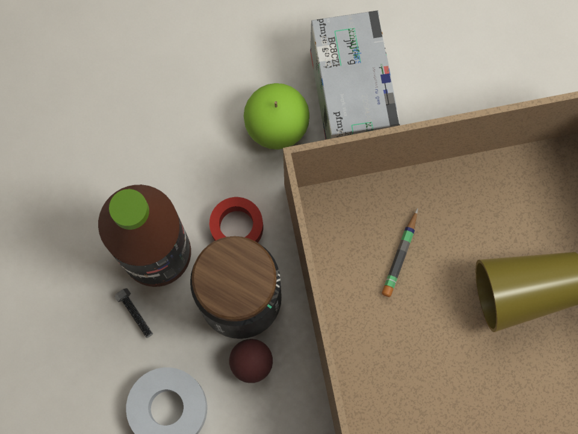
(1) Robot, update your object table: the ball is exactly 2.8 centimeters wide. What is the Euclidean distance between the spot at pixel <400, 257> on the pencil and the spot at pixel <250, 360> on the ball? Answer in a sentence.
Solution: A string stretched from the spot at pixel <400, 257> on the pencil to the spot at pixel <250, 360> on the ball would measure 12.5 centimeters.
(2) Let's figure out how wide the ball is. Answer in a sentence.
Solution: Measured across, the ball comes to 2.8 centimeters.
